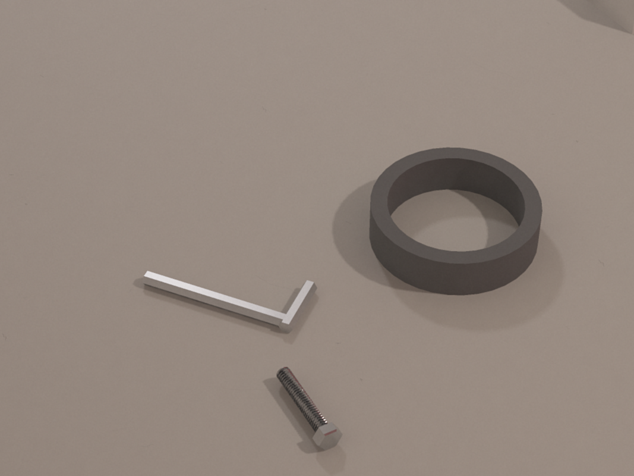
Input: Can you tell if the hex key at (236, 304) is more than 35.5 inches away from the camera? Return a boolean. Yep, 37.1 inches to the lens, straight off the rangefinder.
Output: true
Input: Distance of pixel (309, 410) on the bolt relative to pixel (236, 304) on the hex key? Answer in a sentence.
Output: I get 3.6 inches.
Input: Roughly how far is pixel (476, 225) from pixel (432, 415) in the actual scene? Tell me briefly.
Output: 6.1 inches
